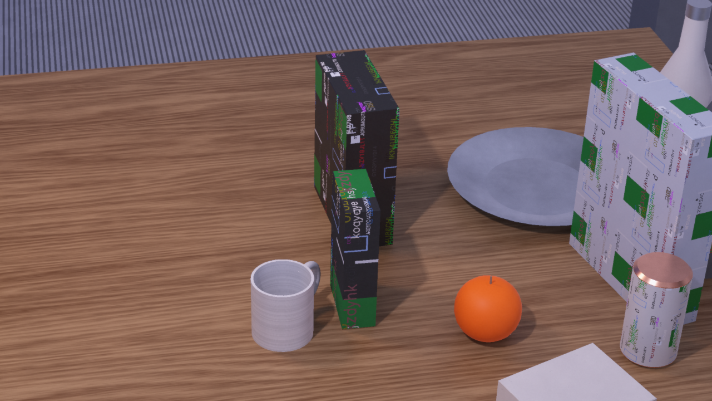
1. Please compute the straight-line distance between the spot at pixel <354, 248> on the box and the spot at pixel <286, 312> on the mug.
0.3ft
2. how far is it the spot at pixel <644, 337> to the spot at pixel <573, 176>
1.3ft
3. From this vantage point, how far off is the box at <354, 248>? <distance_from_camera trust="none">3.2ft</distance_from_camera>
5.1ft
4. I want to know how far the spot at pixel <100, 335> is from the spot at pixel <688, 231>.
2.3ft
